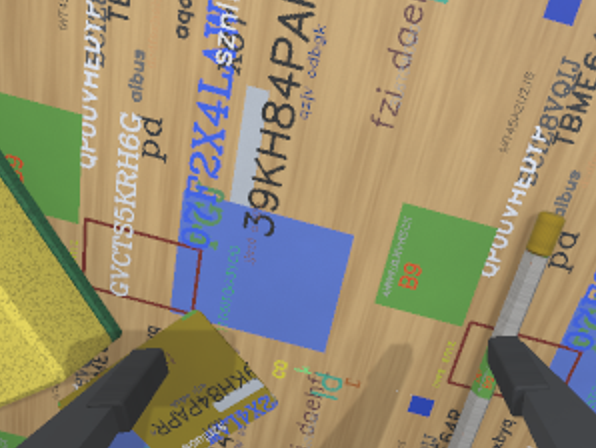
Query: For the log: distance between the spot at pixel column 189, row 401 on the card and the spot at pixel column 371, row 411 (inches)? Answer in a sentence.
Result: My estimate is 3.1 inches.
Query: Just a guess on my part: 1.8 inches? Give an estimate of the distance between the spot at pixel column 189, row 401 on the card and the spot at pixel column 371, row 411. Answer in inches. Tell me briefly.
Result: Approximately 3.1 inches.
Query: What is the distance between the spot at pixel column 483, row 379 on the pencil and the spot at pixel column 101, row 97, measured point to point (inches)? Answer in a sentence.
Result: I get 6.7 inches.
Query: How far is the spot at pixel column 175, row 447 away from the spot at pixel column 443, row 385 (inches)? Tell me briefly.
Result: ~4.9 inches
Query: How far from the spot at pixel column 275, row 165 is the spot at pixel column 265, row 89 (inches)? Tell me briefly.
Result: About 1 inch, straight-line.
